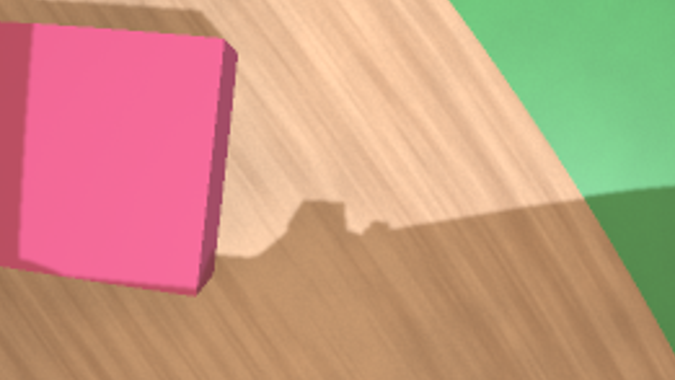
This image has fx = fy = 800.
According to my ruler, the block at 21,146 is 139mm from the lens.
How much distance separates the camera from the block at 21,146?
139mm.
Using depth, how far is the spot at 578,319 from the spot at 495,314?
About 19mm.
